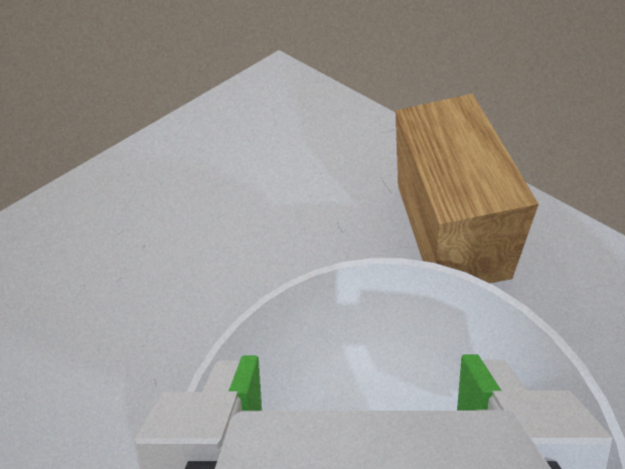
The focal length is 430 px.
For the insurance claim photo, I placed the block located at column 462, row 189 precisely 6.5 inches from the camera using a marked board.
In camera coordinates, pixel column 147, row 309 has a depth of 8.7 inches.
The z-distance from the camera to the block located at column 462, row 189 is 6.5 inches.
